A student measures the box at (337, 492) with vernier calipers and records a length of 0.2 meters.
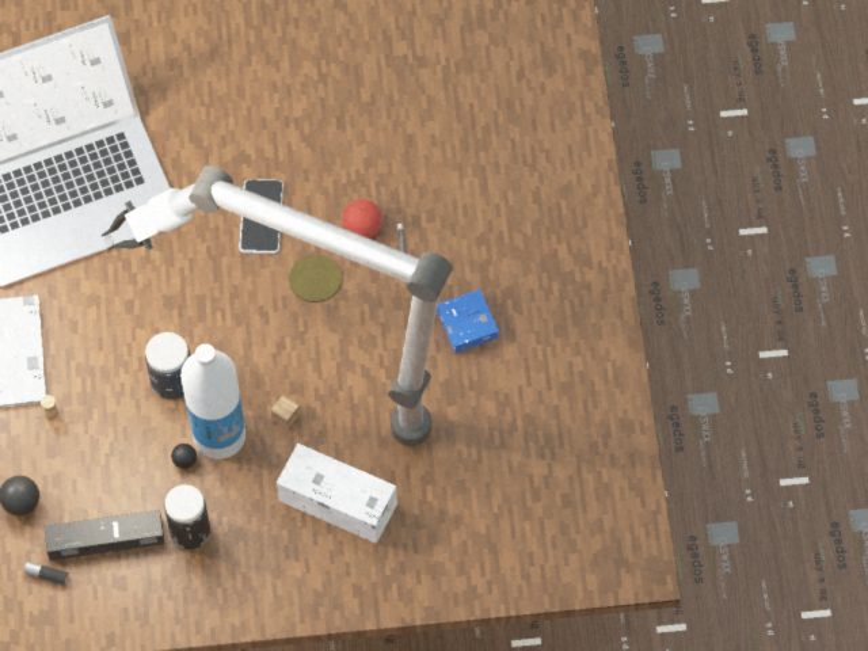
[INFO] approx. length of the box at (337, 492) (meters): 0.2
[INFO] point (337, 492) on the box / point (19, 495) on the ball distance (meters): 0.6
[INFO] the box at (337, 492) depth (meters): 5.5
